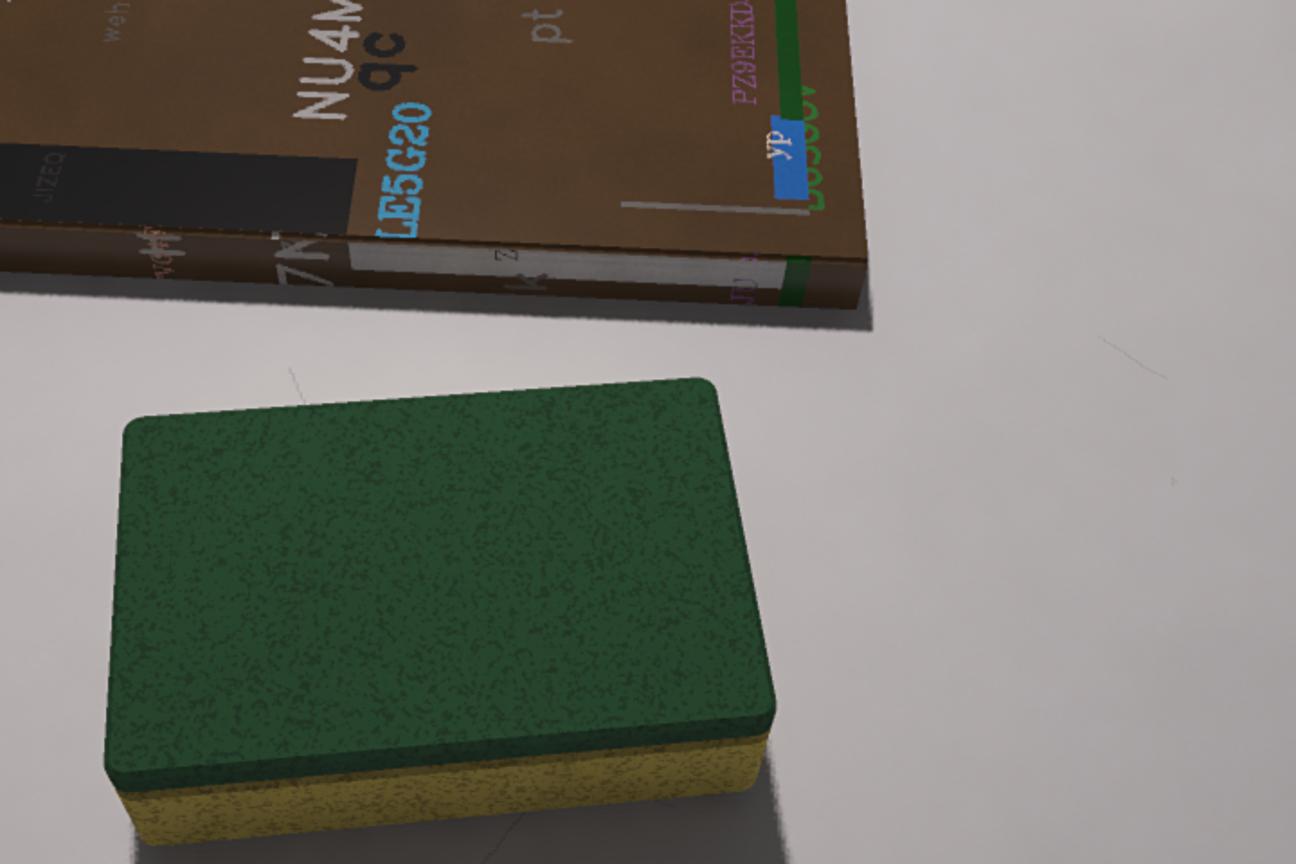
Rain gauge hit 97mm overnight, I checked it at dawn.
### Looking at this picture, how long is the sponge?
I'd put the sponge at 94mm.

